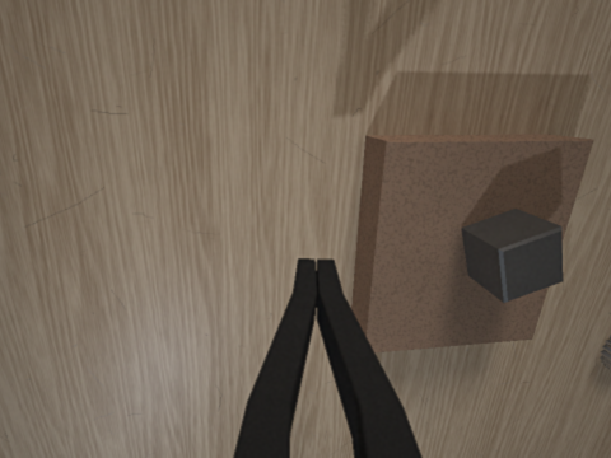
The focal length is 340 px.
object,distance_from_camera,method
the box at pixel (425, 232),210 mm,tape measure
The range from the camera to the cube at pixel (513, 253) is 183 mm.
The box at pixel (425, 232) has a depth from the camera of 210 mm.
